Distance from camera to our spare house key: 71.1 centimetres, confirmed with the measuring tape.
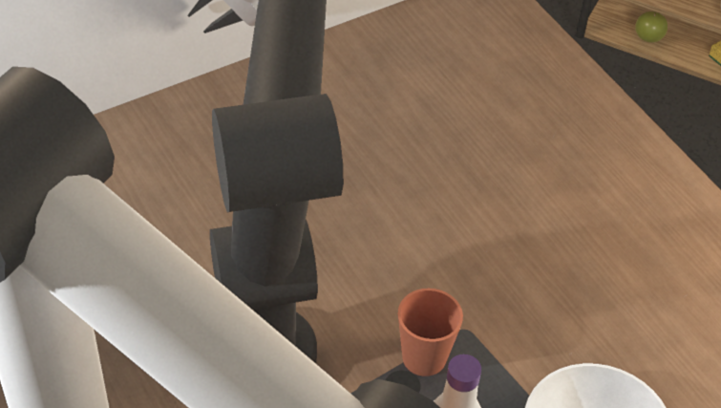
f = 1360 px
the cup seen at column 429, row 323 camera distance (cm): 151
